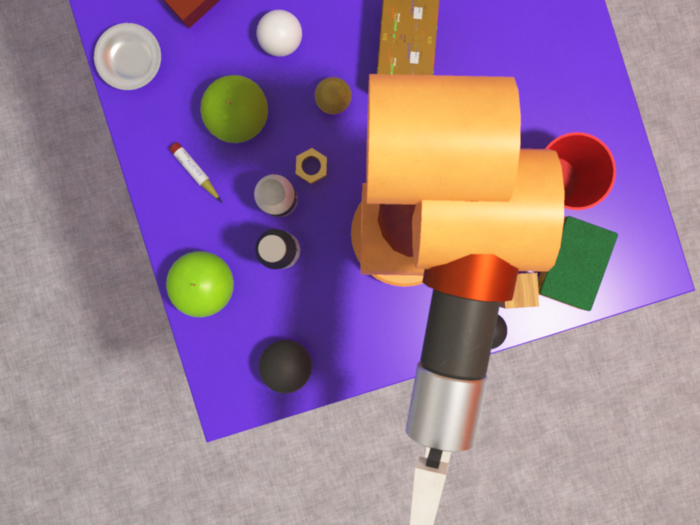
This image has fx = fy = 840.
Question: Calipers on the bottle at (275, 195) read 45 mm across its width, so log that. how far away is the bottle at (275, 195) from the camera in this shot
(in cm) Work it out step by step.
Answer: Real size ≈ 4.5 cm (from the question)
Endpoints: (262, 209), (289, 182)
Apparent size = √((289 − 262)² + (209 − 182)²) = 38 px
Depth = focal length × real size ÷ apparent size = 840 × 4.5 ÷ 38 = 99.5 cm
